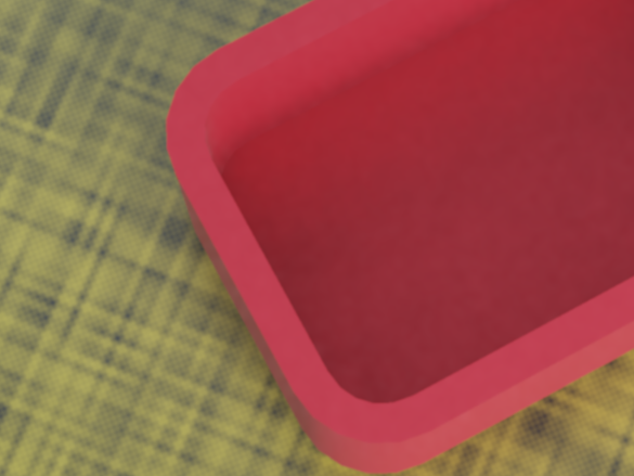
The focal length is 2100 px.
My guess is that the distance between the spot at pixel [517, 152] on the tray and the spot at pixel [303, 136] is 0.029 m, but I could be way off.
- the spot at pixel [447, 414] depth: 0.308 m.
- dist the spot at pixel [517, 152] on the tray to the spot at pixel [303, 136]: 0.036 m.
